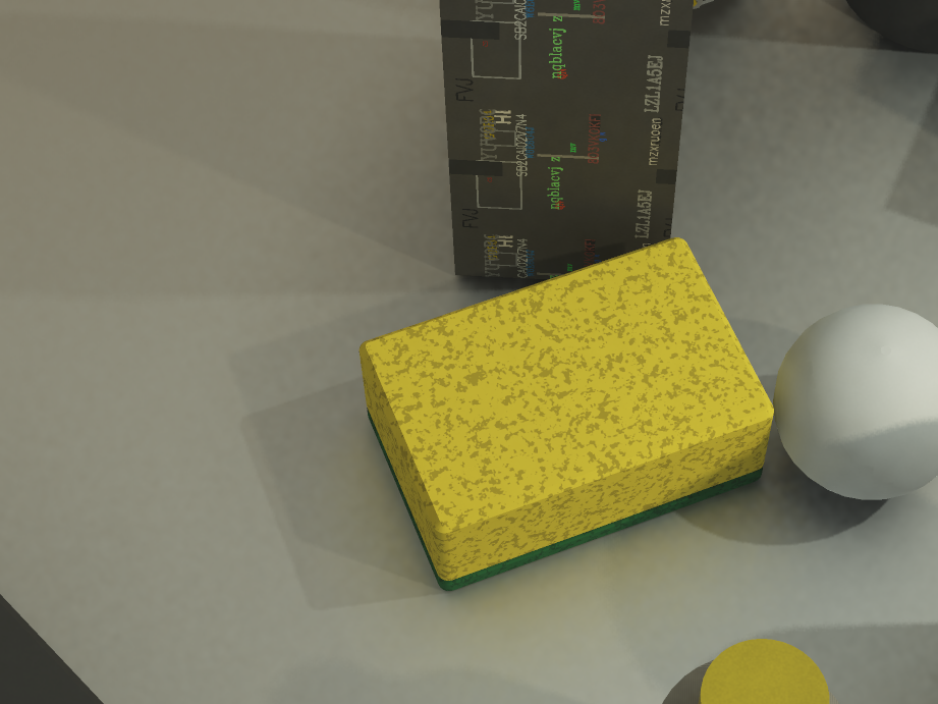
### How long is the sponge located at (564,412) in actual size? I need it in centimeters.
10.7 cm

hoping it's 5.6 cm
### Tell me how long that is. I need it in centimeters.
10.7 cm

